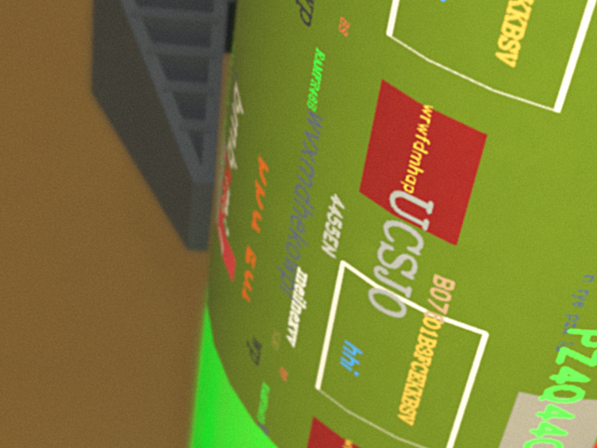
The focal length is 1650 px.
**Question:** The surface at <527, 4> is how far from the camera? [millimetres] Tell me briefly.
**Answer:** 161 mm or so.

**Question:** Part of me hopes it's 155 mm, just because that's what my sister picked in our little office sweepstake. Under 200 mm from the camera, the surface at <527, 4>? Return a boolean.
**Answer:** True

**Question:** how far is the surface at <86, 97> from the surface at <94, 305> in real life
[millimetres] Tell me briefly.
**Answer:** Roughly 633 mm.

